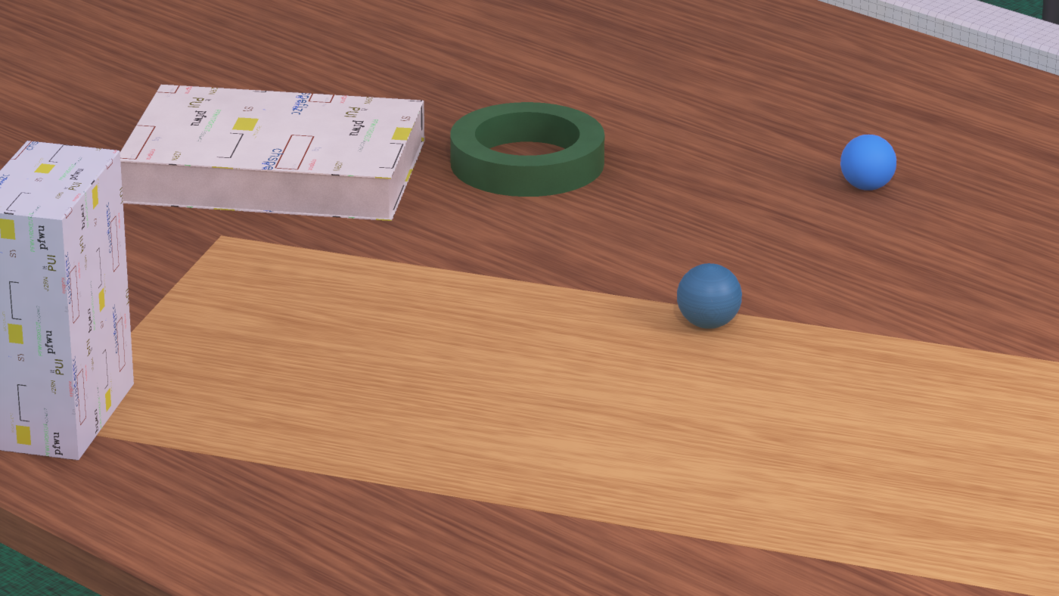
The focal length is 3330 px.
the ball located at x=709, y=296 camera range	2.16 m
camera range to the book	2.36 m
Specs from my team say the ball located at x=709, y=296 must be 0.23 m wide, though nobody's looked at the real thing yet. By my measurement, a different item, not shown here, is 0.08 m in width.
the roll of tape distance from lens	2.36 m
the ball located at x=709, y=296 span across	0.04 m
